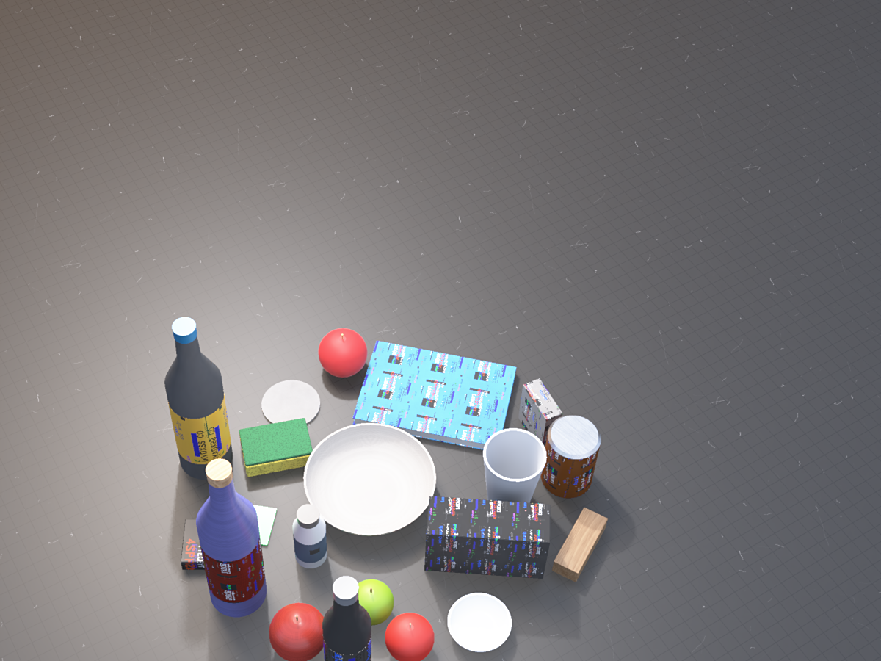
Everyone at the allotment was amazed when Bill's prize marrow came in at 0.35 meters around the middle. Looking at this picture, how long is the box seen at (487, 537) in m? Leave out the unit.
0.16
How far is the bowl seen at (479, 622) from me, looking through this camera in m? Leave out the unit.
1.82
